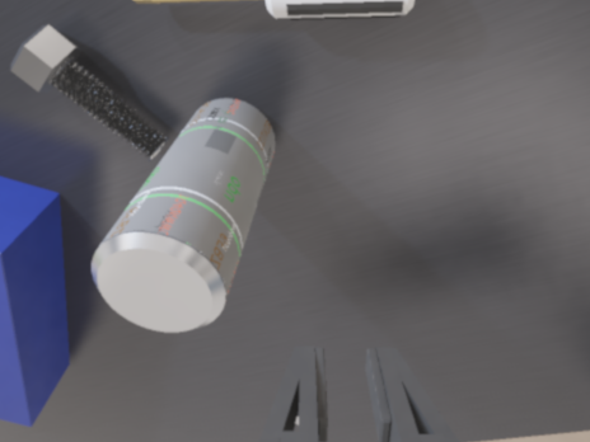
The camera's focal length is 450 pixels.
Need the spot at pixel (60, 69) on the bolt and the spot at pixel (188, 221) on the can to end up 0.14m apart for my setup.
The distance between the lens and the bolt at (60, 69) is 0.242m.
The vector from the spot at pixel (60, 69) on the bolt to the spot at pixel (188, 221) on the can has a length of 0.138m.
